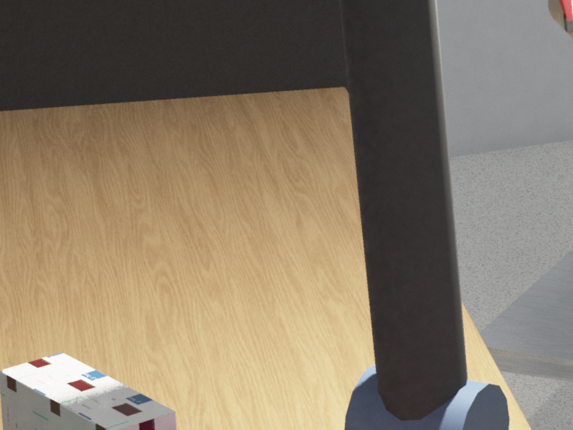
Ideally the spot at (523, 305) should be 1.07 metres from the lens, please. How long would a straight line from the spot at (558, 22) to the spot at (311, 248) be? About 0.58 metres
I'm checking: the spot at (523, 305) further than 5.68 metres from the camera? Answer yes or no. No
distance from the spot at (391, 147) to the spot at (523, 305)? About 1.49 metres
